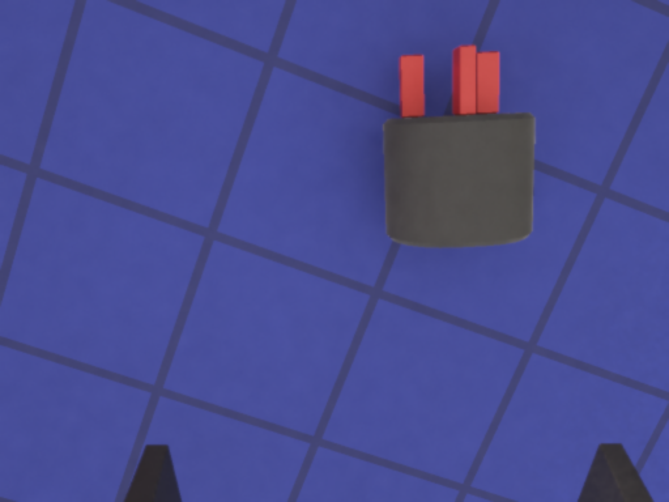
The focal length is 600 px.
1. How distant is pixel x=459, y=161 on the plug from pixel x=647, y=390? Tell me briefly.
Roughly 119 mm.
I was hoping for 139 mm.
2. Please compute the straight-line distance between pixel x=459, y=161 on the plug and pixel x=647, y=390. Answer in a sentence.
The distance is about 119 mm.
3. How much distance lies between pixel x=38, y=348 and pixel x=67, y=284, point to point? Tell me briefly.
Close to 24 mm.
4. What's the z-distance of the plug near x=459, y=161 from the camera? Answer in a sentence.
I'd say 153 mm.
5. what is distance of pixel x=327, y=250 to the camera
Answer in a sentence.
It's 193 mm away.
